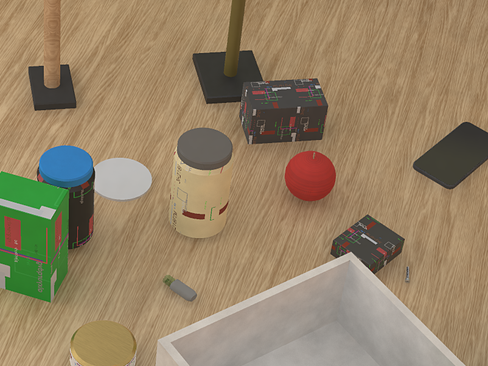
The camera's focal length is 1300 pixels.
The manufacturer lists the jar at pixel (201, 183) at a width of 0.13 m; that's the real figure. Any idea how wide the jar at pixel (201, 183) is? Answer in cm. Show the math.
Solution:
Actual size ≈ 13.0 cm (as stated)
So the width is 13.0 cm.
